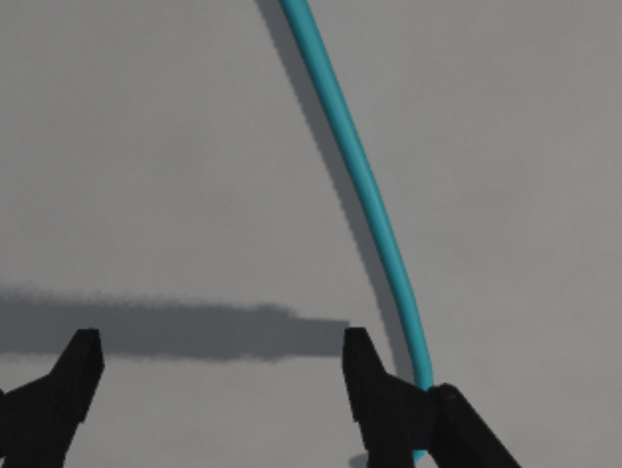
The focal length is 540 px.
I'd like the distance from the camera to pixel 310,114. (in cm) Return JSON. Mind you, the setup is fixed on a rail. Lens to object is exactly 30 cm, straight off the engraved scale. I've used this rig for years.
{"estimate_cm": 30}
